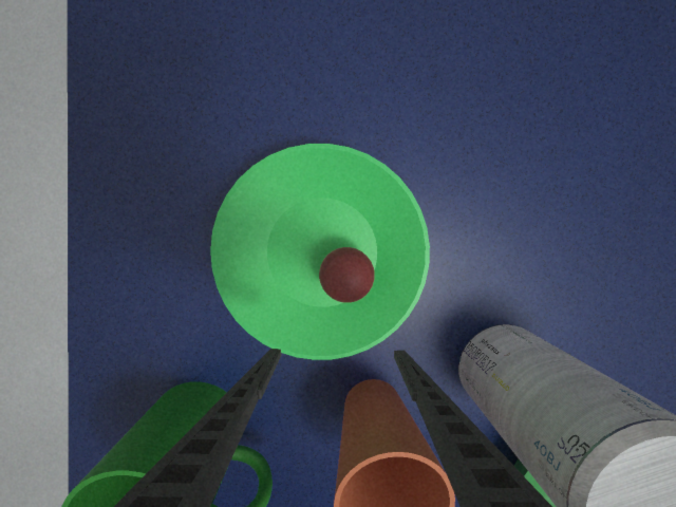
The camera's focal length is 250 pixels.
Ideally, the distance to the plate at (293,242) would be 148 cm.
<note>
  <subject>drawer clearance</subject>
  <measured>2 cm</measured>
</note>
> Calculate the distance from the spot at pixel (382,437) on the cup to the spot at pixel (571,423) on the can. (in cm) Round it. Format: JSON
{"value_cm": 10}
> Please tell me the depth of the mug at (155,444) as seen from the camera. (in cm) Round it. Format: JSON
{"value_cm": 16}
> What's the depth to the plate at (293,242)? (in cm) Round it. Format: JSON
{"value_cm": 20}
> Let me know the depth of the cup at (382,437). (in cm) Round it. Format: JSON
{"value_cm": 15}
